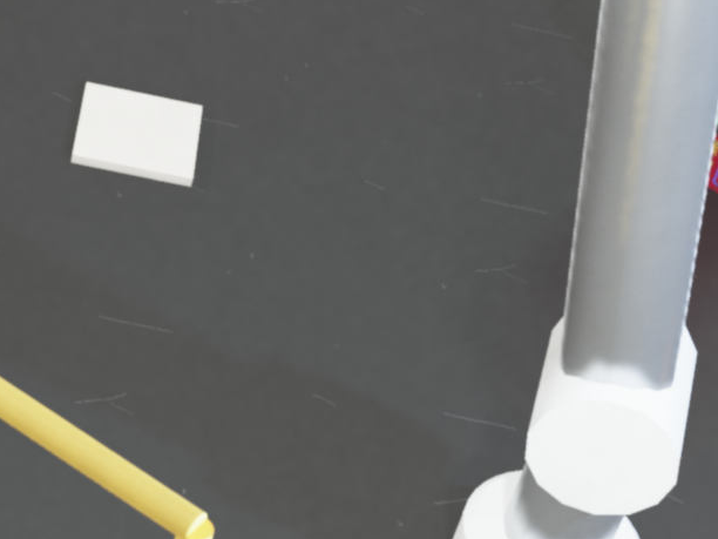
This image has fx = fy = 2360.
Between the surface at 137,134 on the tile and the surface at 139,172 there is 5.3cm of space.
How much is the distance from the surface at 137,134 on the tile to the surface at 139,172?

5.3cm

